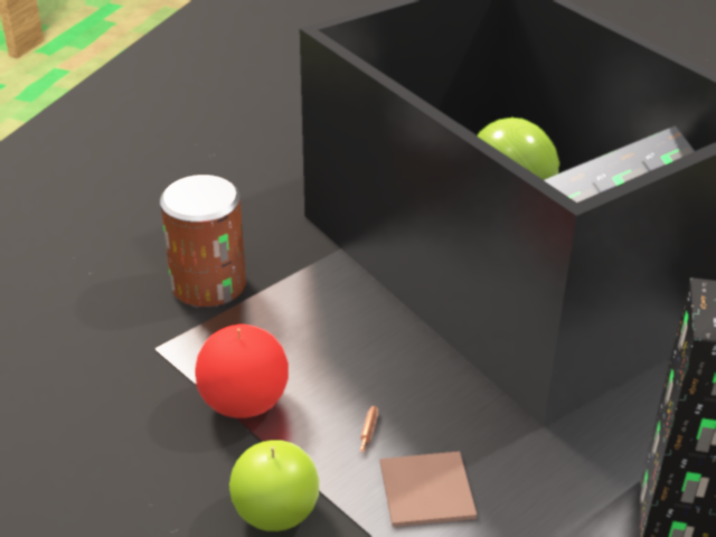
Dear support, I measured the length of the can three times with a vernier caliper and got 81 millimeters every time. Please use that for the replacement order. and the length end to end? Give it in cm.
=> 8.1 cm
